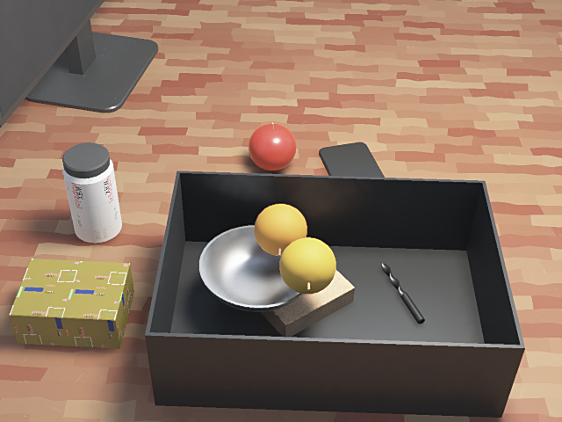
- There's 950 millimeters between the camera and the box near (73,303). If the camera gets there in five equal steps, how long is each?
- 190 millimeters
